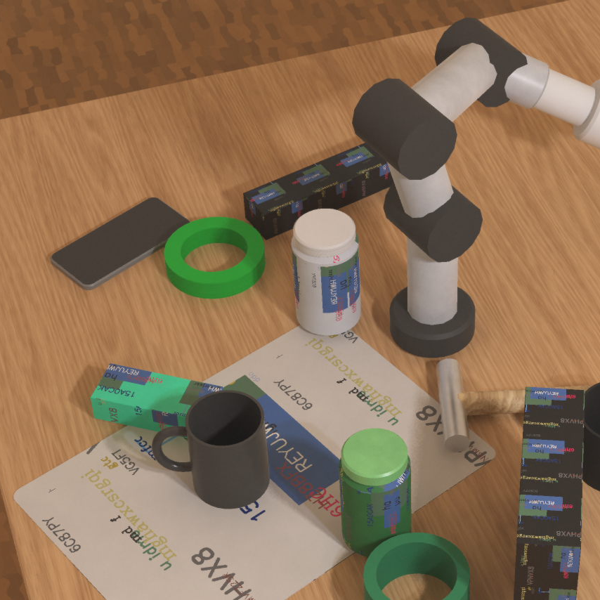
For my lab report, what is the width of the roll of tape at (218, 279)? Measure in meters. 0.11 metres
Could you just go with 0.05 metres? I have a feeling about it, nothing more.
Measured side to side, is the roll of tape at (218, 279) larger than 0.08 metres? Yes
